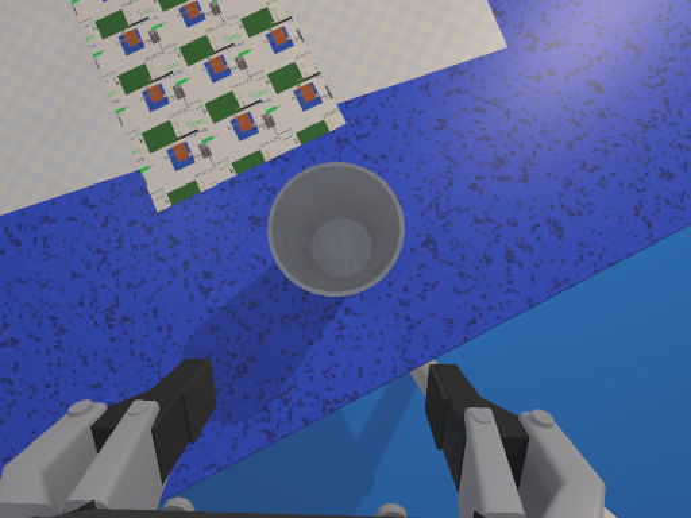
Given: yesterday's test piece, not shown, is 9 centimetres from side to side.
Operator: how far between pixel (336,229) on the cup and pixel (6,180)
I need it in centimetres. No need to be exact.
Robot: 35 centimetres.
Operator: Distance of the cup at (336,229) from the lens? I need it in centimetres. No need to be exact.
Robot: 29 centimetres.
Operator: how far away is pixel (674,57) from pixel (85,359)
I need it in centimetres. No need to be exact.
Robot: 65 centimetres.
